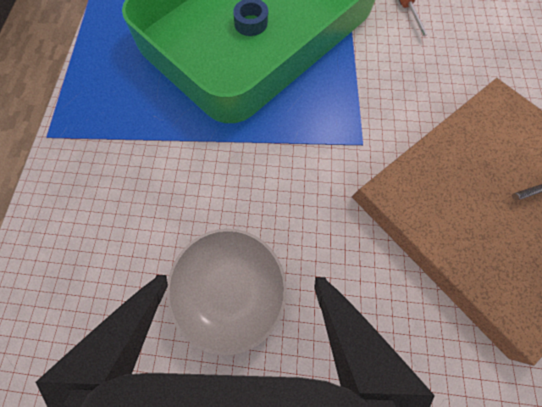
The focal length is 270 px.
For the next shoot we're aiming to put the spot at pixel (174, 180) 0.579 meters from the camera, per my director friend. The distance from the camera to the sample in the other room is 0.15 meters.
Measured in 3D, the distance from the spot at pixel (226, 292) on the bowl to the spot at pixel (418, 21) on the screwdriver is 0.448 meters.
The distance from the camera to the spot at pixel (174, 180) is 0.319 meters.
